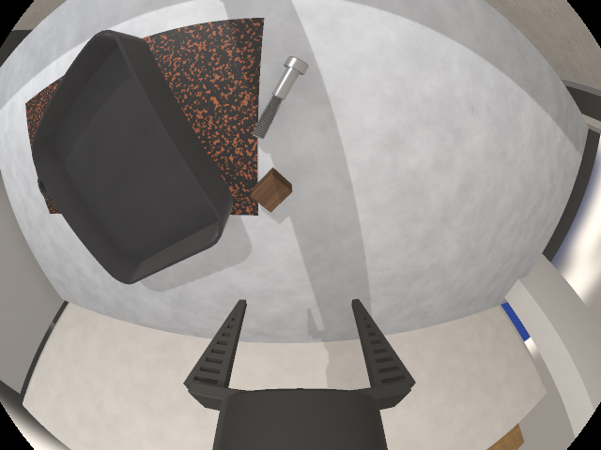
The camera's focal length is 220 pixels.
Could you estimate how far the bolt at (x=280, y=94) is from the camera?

Around 19.9 cm.

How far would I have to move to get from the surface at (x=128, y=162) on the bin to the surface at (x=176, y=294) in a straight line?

About 28.3 cm, straight-line.

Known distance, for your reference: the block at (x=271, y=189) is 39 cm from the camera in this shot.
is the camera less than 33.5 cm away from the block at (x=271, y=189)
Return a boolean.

False

